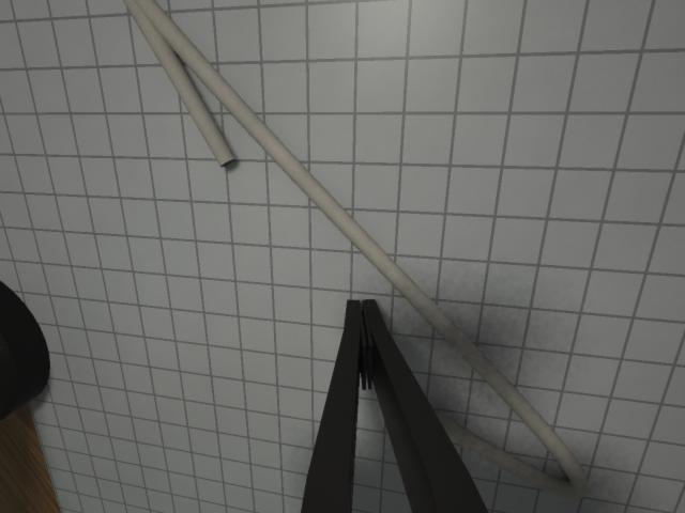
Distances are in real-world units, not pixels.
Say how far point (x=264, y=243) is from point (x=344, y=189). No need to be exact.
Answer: 4 centimeters.
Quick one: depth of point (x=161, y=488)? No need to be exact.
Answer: 21 centimeters.
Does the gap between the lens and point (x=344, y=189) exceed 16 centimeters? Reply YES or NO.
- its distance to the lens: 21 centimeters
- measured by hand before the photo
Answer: YES.
